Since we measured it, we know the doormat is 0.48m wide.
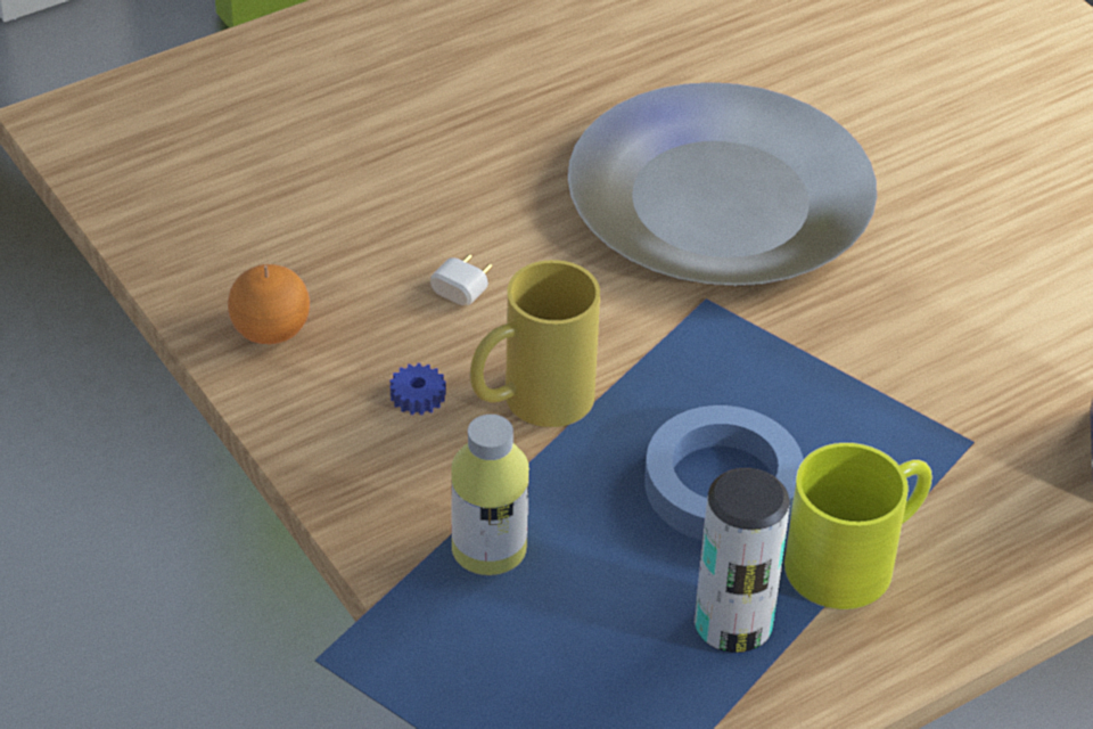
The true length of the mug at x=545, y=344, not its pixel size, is 0.12m.
